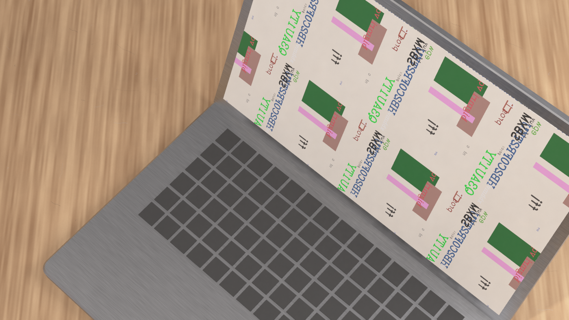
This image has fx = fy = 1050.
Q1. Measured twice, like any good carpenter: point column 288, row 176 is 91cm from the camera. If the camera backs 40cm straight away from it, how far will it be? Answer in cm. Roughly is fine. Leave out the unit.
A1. 131

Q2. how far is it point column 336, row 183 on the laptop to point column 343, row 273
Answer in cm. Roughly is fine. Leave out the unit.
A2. 8

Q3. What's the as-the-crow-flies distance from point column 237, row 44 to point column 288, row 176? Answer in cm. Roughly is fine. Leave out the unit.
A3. 12

